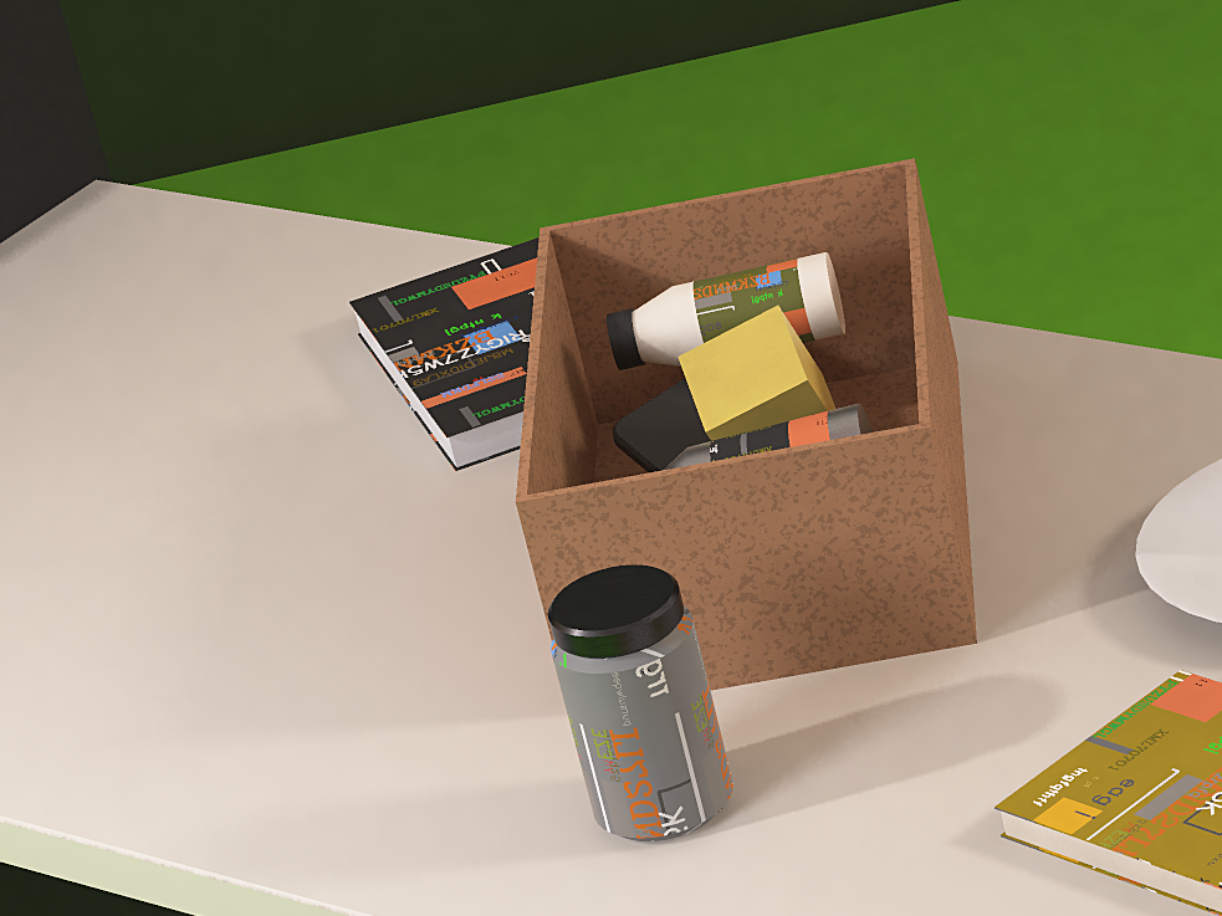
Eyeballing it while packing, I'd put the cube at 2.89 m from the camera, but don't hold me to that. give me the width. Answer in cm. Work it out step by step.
Distance from the camera ≈ 256.3 cm
Edges: (694, 400), (809, 356)
Span in the image = √((809 - 694)² + (400 - 356)²) = 123 px
Focal length ≈ 5220 px
Physical span = distance from the camera × span in the image / focal length = 256.3 × 123 / 5220 = 6.0 cm
